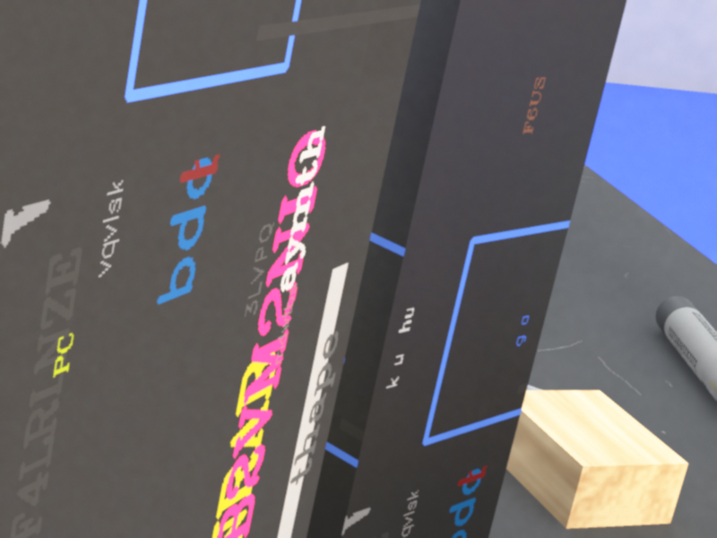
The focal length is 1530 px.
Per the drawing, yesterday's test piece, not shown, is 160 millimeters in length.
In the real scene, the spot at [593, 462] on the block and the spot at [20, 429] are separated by 288 millimeters, point to point.
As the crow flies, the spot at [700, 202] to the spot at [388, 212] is 3310 millimeters.
